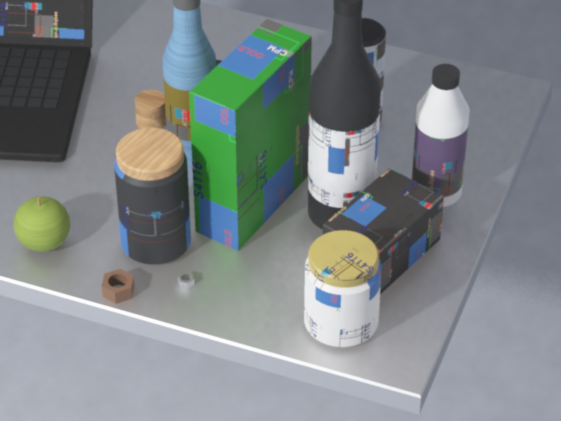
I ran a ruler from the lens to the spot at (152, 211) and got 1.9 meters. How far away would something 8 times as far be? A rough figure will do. 15.2 meters
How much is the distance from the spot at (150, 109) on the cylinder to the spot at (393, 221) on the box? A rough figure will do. about 0.4 meters
